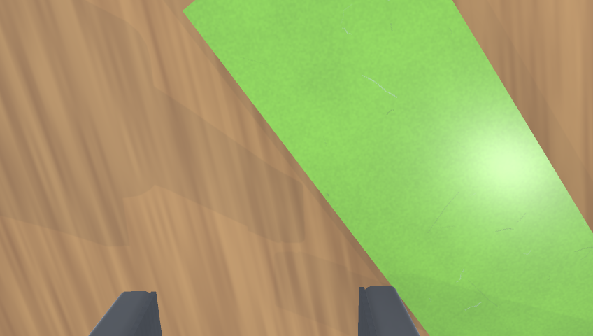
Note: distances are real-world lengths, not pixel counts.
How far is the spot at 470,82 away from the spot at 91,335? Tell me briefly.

Looks like 9 cm.

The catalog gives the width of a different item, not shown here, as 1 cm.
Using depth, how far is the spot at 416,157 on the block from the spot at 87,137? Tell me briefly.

Somewhere around 10 cm.

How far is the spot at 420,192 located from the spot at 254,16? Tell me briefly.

Straight line: 5 cm.

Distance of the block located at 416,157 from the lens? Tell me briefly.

Depth: 11 cm.

